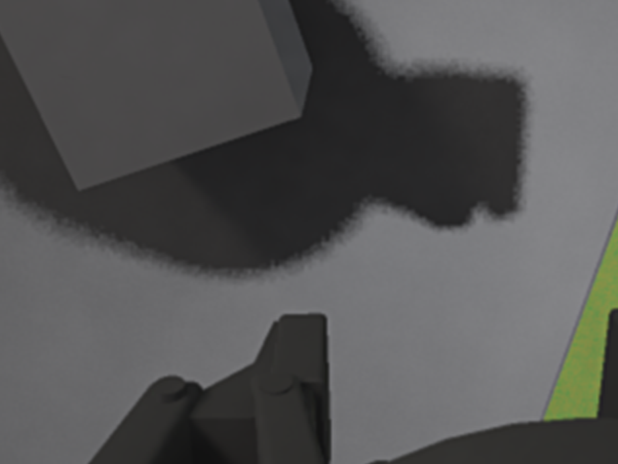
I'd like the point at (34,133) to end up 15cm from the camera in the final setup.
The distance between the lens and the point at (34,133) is 18.6cm.
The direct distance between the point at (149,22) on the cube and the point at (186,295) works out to 9.1cm.
